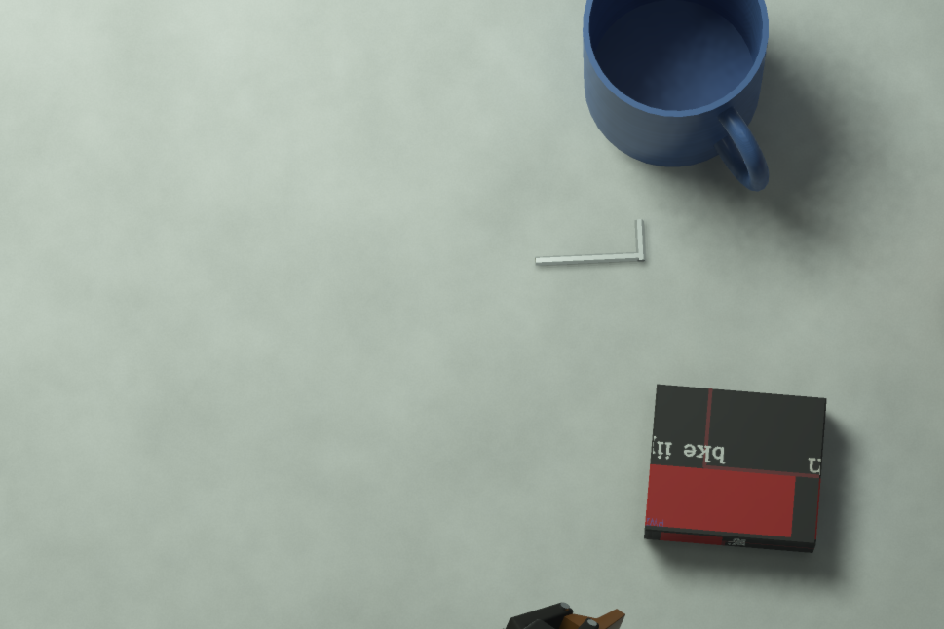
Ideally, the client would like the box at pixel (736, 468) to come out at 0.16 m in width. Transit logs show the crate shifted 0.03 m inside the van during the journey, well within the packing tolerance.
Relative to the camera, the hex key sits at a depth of 1.84 m.
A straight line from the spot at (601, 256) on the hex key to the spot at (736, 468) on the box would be 0.13 m long.
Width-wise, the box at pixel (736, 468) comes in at 0.08 m.
